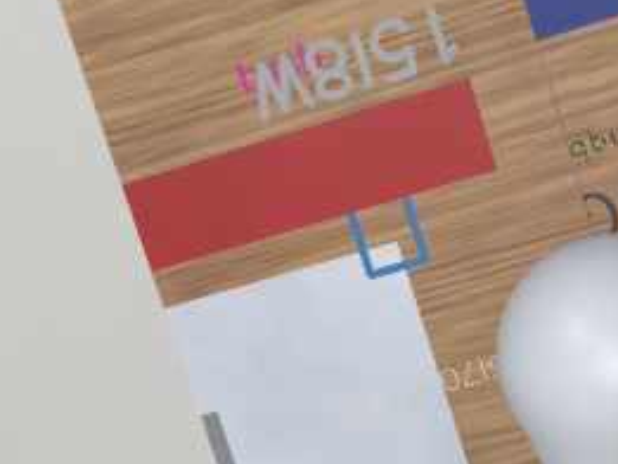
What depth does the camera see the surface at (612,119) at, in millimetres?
313 millimetres.

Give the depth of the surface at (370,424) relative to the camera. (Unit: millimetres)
341 millimetres.

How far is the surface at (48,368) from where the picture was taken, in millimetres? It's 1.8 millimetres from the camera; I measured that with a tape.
Roughly 358 millimetres. The 1.8 millimetres figure must have the wrong number or unit.

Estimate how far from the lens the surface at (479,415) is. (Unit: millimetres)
334 millimetres.

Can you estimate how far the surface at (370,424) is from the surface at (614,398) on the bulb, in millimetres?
88 millimetres.

